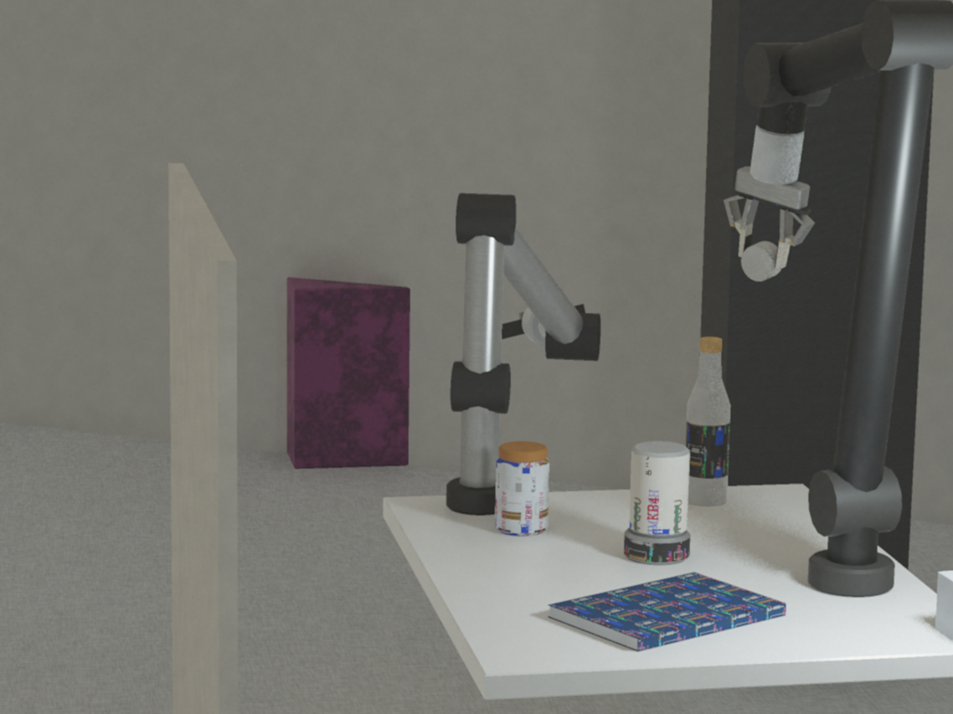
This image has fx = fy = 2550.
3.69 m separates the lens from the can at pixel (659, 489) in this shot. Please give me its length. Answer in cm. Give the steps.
Distance from the camera = 369.0 cm (from the question)
Opposite edges: (657, 537), (660, 441)
Apparent size = √((660 − 657)² + (537 − 441)²) = 96 px
Actual size = distance from the camera × apparent size / focal length = 369.0 × 96 / 2550 = 13.9 cm
